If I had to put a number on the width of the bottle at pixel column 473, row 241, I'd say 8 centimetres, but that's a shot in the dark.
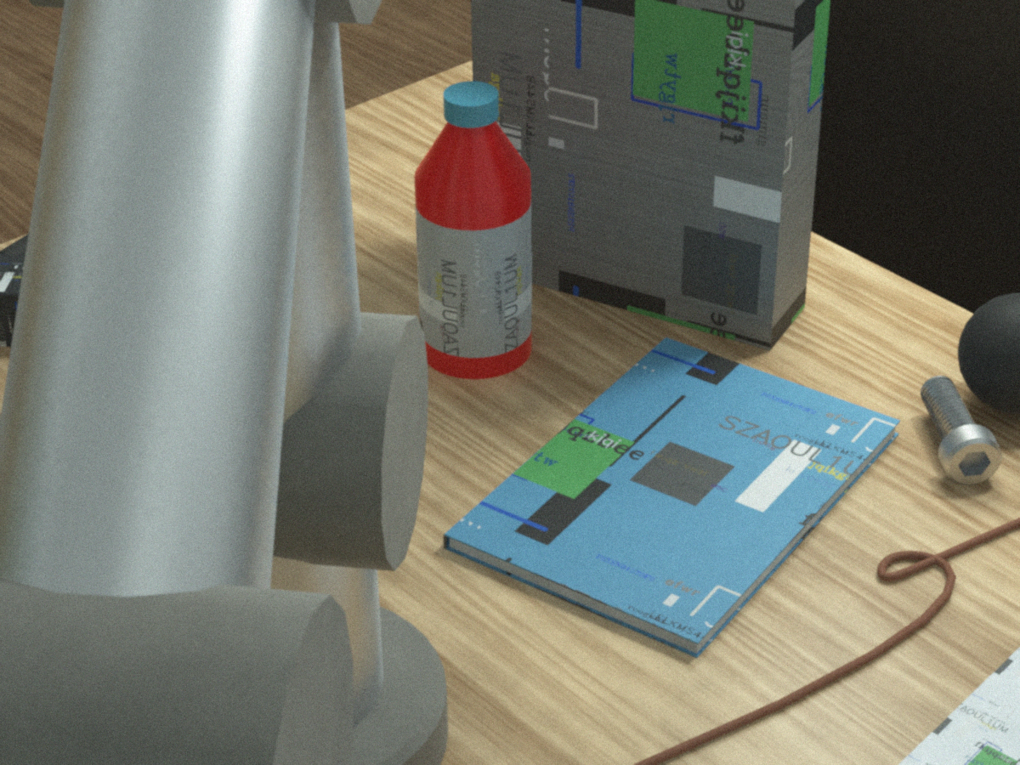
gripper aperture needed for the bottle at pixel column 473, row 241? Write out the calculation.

Depth ≈ 117.6 cm
Endpoints: (417, 230), (531, 229)
Apparent size = √((531 - 417)² + (230 - 229)²) = 114 px
Focal length ≈ 2120 px
Actual size = depth × apparent size / focal length = 117.6 × 114 / 2120 = 6.3 cm
